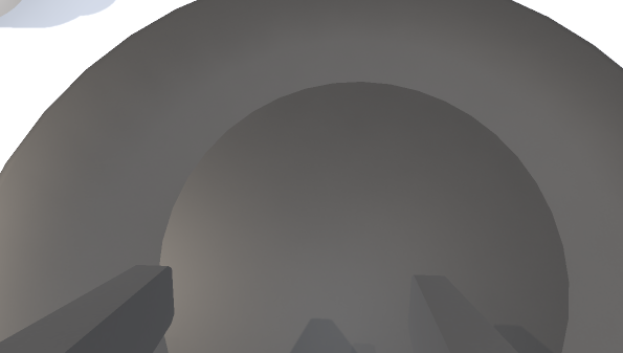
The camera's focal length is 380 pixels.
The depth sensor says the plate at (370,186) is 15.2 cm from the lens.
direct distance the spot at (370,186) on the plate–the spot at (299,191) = 2.9 cm
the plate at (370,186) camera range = 15.2 cm
